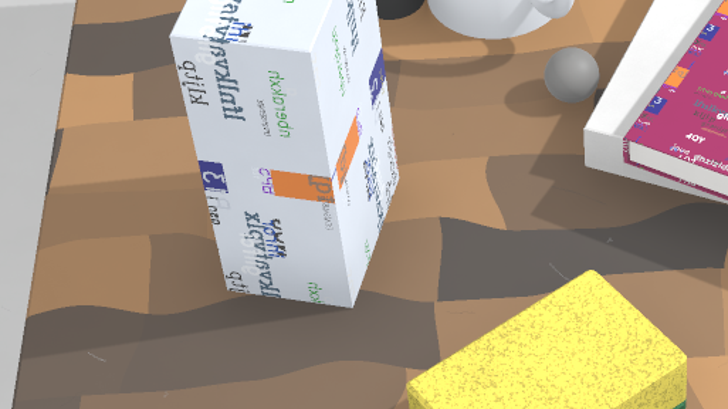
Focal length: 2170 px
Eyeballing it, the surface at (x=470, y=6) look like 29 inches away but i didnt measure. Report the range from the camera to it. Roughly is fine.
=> Roughly 46 inches
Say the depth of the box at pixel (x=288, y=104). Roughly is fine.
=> Roughly 38 inches
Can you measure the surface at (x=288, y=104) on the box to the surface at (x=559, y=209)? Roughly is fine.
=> Roughly 7 inches
